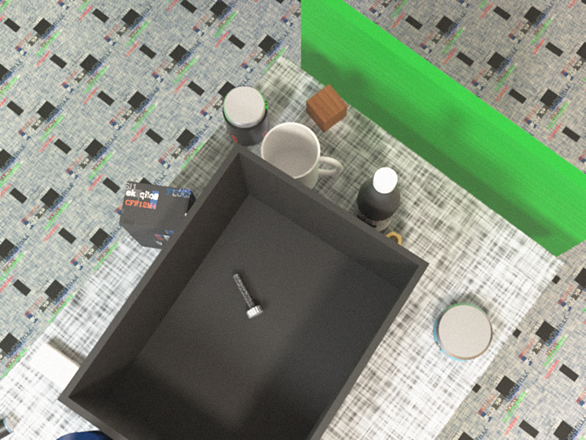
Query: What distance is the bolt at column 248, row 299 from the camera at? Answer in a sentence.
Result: The camera is separated from the bolt at column 248, row 299 by 124.4cm.
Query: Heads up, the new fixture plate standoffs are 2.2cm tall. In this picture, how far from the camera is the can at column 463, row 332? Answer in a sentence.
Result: The distance between the lens and the can at column 463, row 332 is 121.2cm.
